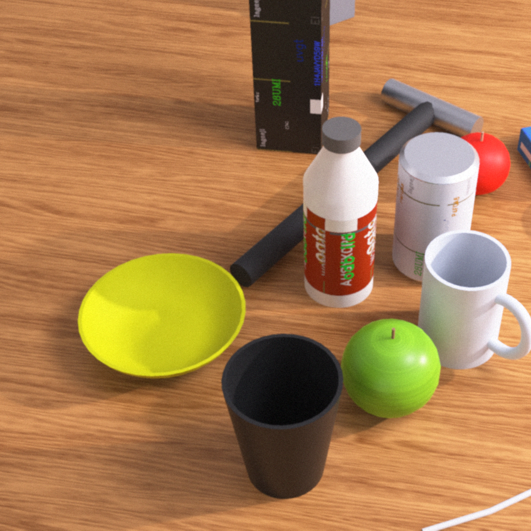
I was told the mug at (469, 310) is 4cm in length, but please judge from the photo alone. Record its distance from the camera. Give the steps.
Actual size ≈ 11.0 cm
Edge pixels: (444, 234), (487, 359)
Apparent size = sqrt((487 - 444)^2 + (359 - 234)^2) = 132 px
Focal length ≈ 1030 px
Distance = focal length * actual size / apparent size = 1030 * 11.0 / 132 = 85.8 cm
